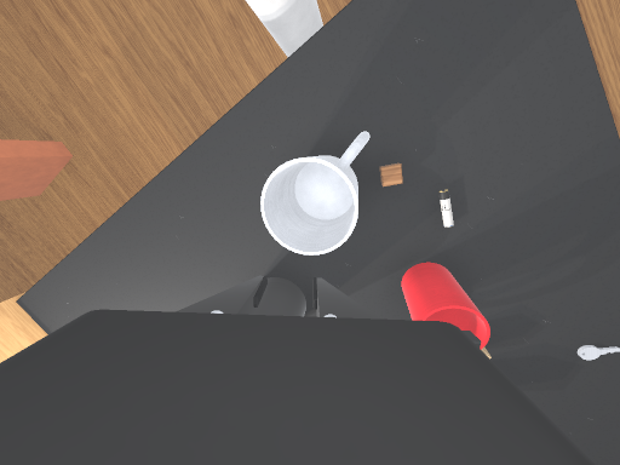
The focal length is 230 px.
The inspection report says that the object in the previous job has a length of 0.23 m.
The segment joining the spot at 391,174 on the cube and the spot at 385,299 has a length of 0.18 m.
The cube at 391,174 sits 0.26 m from the camera.
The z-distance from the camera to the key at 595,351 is 0.3 m.
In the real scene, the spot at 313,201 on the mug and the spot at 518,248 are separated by 0.26 m, point to point.
